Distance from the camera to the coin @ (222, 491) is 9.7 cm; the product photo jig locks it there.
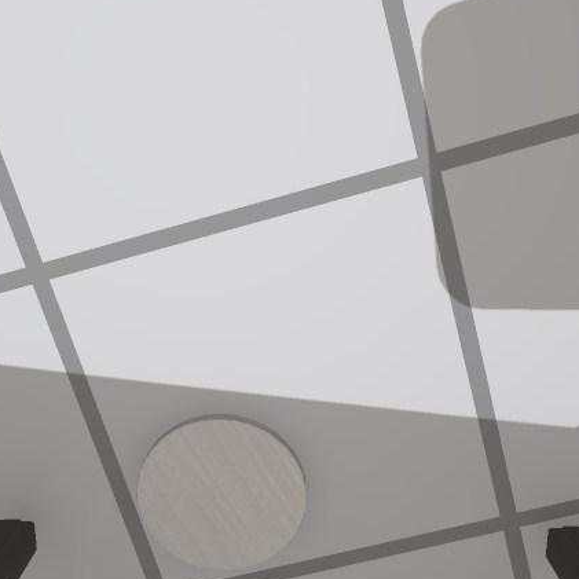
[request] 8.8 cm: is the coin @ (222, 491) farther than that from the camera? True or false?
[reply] true
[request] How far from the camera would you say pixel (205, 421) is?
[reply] 9.4 cm from the camera.
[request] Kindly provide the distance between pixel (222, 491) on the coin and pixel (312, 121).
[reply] 5.9 cm
